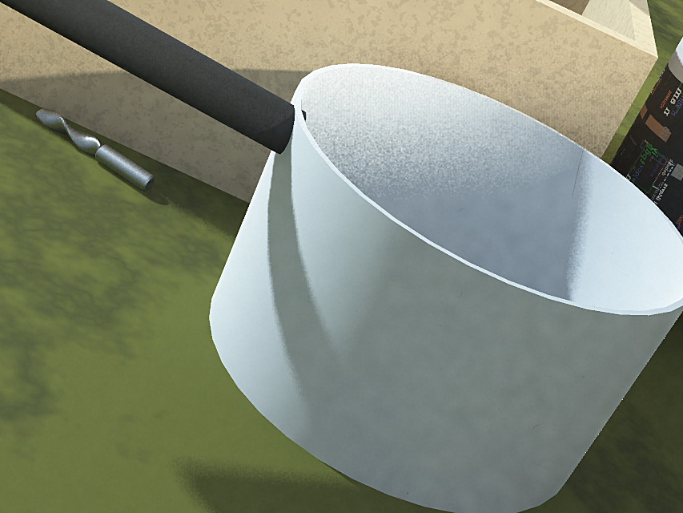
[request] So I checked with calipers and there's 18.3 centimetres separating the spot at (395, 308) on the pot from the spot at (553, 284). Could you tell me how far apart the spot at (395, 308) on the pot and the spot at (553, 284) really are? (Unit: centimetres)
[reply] 18.3
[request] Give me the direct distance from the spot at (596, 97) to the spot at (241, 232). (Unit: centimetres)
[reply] 19.4
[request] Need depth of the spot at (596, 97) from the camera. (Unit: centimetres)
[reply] 65.3
